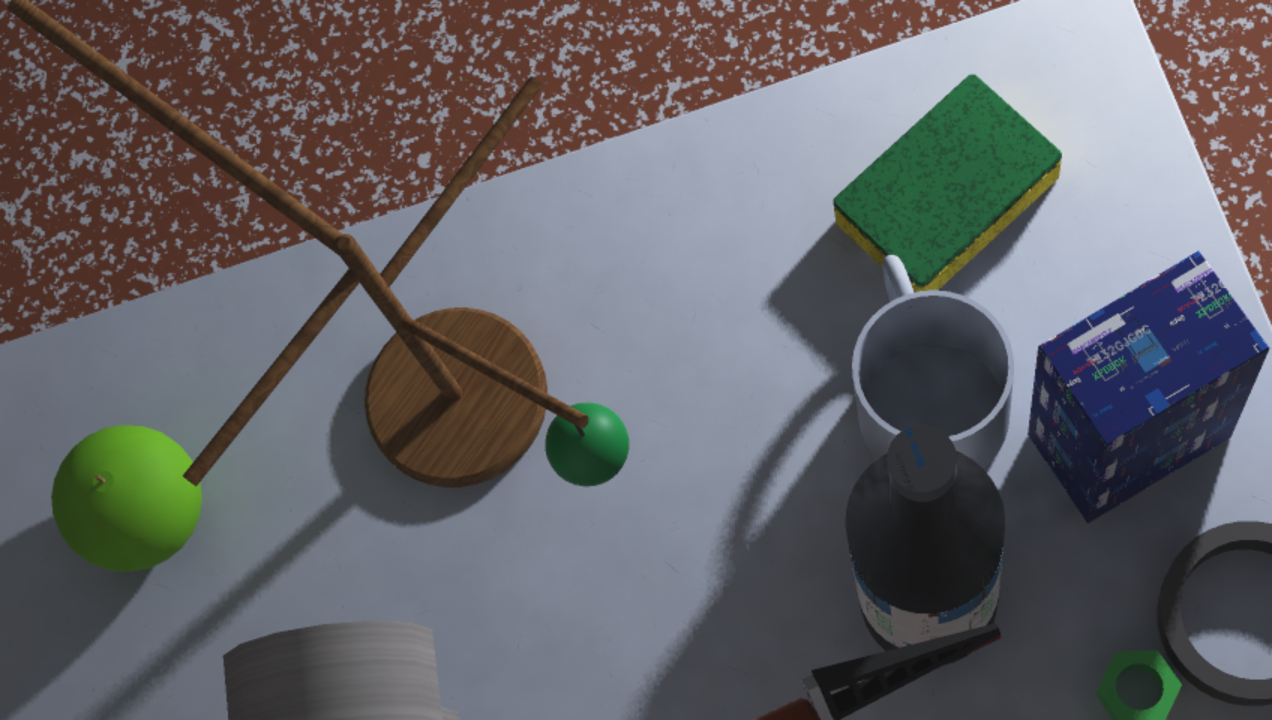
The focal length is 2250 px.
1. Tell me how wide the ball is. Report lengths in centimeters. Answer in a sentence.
The ball has a width of 4.1 cm.
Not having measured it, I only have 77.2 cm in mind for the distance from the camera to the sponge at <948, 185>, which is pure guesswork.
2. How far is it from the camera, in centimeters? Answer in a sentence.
The sponge at <948, 185> is at a depth of 128.7 cm.
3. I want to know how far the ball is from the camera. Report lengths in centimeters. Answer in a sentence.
The distance between the lens and the ball is 112 cm.
